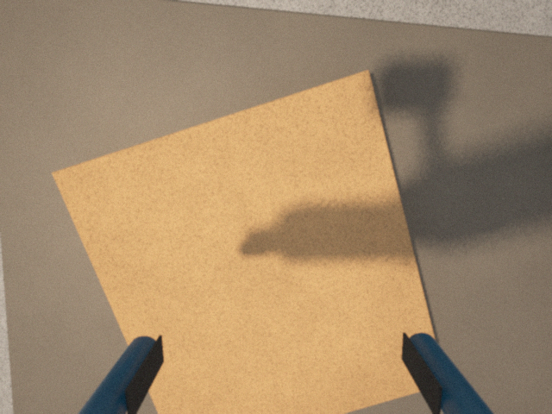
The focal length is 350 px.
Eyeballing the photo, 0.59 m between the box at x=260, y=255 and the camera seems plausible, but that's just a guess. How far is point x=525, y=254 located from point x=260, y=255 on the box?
0.232 m.
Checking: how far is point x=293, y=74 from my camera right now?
0.267 m.
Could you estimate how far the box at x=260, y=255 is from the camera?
0.256 m.
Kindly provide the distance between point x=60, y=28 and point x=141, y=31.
0.06 m.
